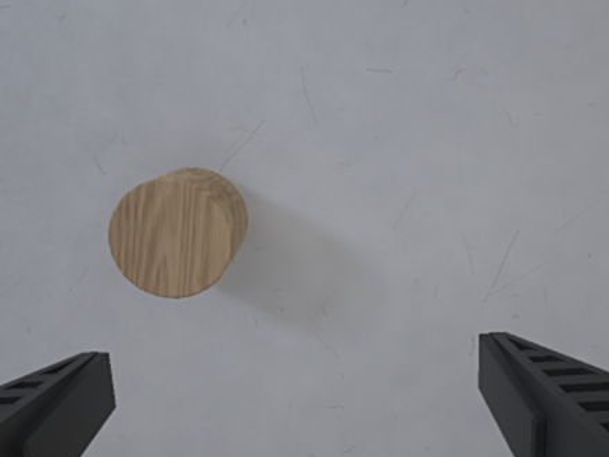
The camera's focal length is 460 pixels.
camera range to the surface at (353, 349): 0.249m
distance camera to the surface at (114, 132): 0.226m
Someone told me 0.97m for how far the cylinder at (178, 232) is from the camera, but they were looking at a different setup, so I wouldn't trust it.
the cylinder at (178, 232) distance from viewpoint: 0.198m
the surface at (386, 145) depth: 0.22m
